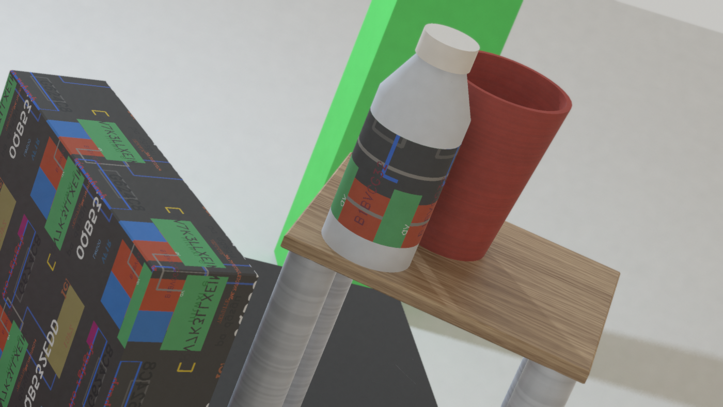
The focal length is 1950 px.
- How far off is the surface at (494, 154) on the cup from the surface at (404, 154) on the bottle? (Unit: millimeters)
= 63
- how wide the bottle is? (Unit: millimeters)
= 50
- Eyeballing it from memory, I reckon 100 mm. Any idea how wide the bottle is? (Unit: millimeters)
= 50
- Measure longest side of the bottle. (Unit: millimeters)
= 131
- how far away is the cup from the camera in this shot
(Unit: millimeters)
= 1024
